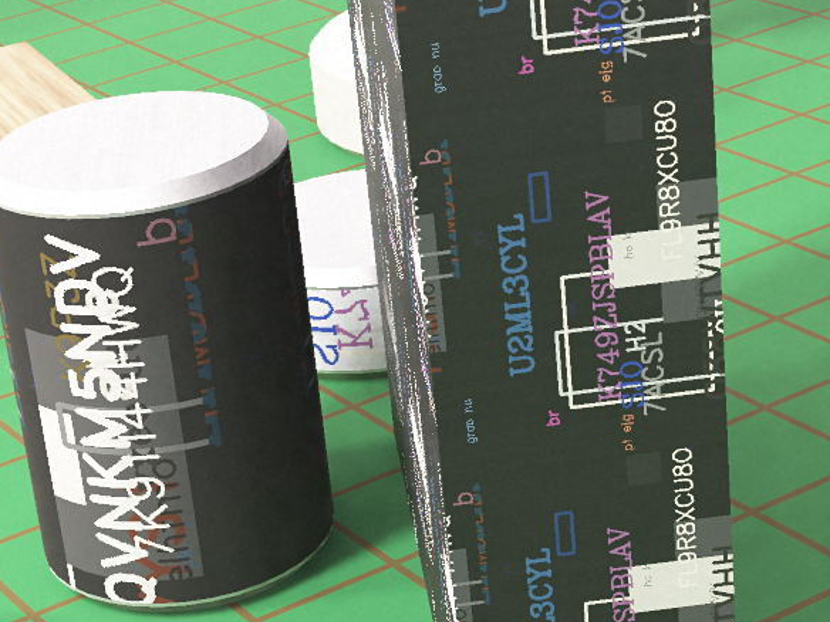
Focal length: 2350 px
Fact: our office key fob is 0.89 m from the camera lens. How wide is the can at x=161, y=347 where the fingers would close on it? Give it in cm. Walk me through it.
Distance ≈ 56.2 cm
Edge pixels: (11, 377), (310, 327)
Apparent span = √((310 − 11)² + (377 − 327)²) = 303 px
Actual span = distance × apparent span / focal length = 56.2 × 303 / 2350 = 7.2 cm
